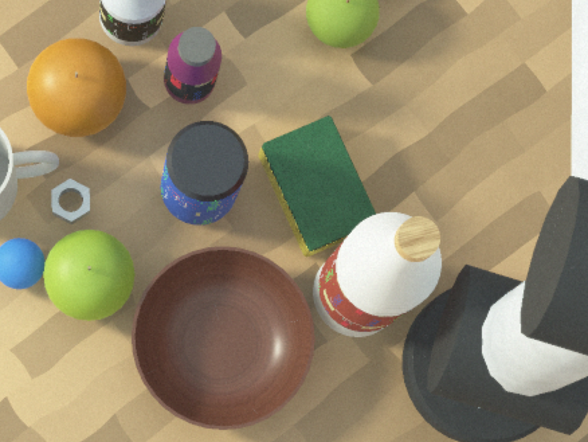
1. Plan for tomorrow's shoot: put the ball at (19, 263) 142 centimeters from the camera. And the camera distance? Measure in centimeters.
150 cm
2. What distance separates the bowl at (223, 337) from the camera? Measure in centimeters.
155 cm
